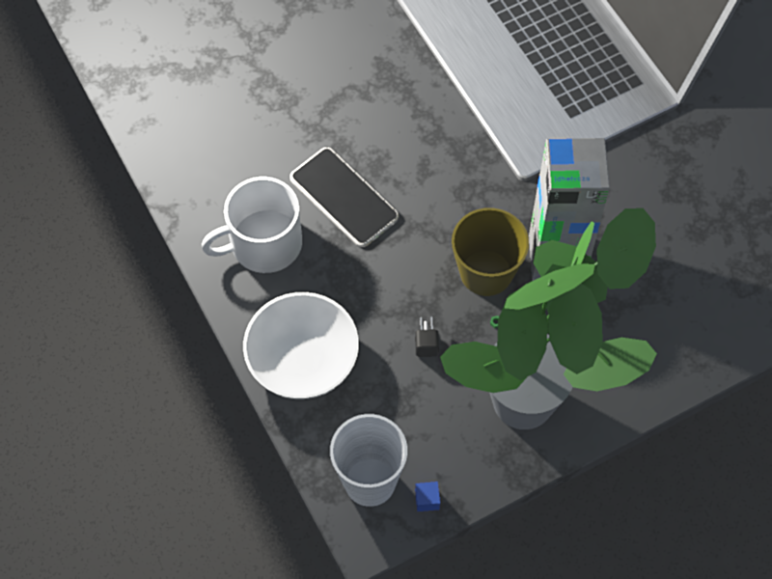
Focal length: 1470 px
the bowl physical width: 0.13 m
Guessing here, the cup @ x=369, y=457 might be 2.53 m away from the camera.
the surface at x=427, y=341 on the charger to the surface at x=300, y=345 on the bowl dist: 0.15 m
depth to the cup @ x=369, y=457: 1.7 m
